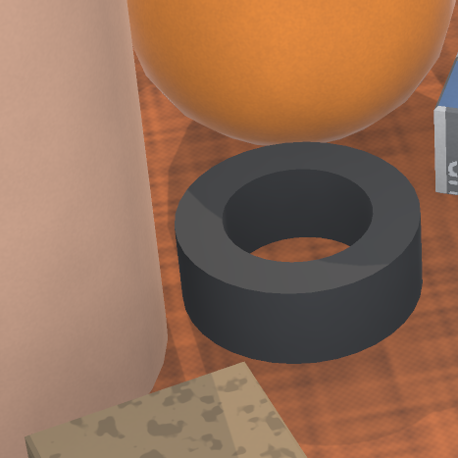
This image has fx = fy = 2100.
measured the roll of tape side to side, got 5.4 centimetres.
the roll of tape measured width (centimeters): 5.4
